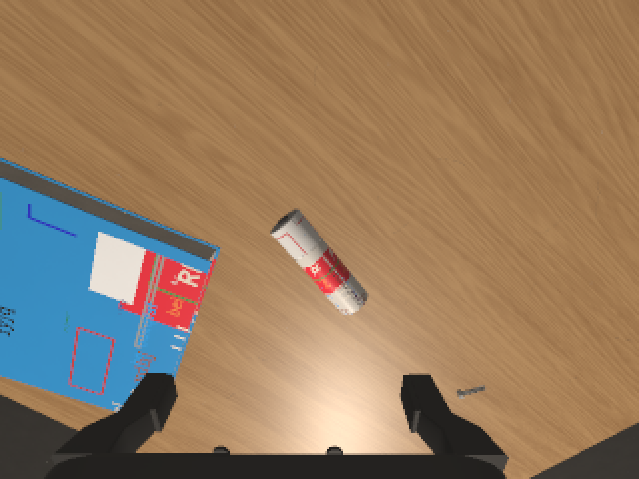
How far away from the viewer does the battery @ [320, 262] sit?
20.6 centimetres, roughly.
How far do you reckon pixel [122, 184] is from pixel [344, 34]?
Roughly 14.3 centimetres in a straight line.
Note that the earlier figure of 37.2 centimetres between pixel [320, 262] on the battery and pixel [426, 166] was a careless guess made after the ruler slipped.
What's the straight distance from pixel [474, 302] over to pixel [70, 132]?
That's roughly 25.9 centimetres.
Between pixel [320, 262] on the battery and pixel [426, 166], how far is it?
approx 7.8 centimetres
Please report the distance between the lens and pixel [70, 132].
Approximately 20.4 centimetres.
